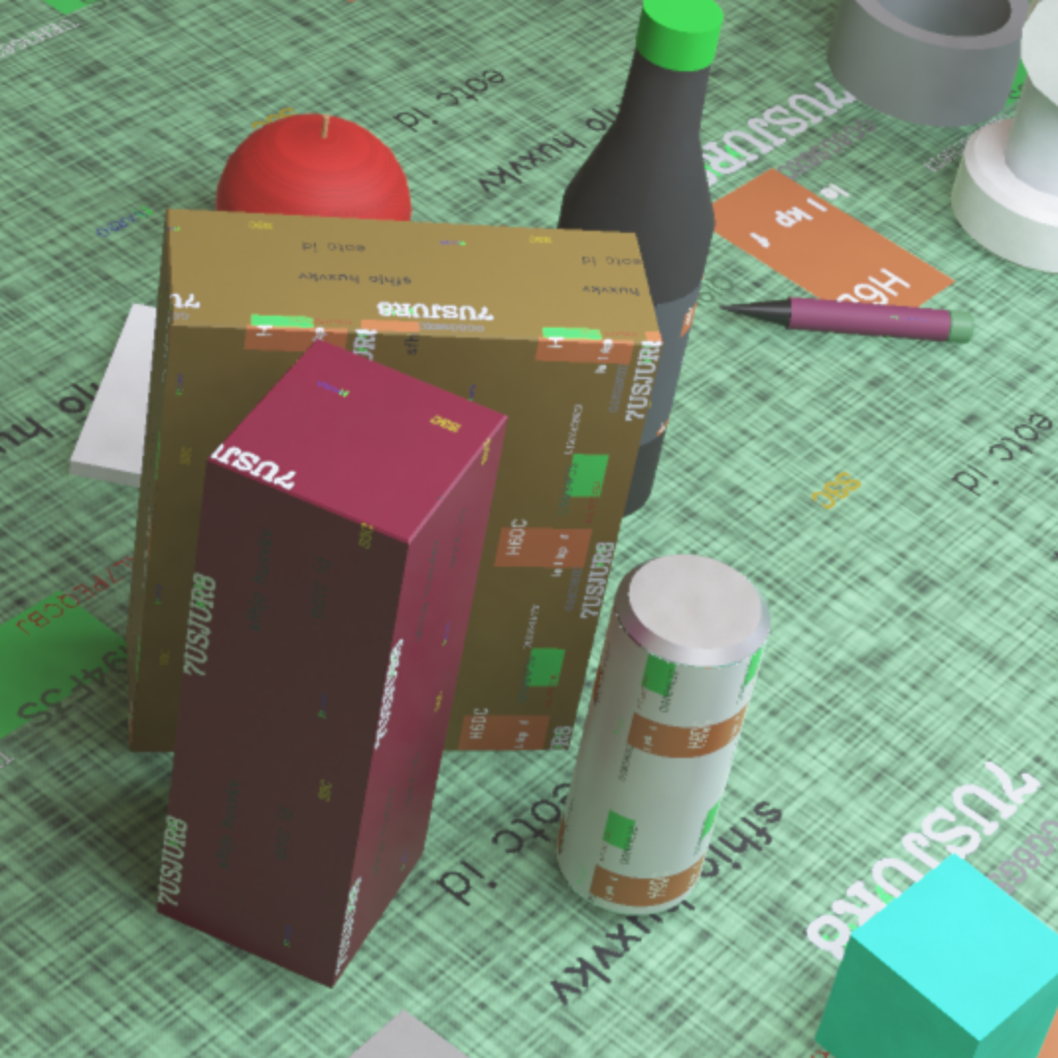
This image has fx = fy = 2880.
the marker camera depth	131 centimetres
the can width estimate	5 centimetres
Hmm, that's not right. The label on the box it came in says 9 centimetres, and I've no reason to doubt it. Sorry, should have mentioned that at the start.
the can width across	9 centimetres
